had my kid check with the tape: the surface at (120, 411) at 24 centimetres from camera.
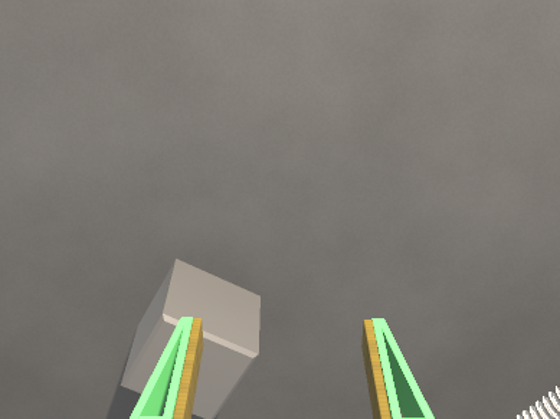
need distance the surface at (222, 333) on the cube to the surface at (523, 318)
10.4 centimetres.
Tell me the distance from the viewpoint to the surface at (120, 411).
24 centimetres.
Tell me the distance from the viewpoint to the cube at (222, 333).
18.9 centimetres.
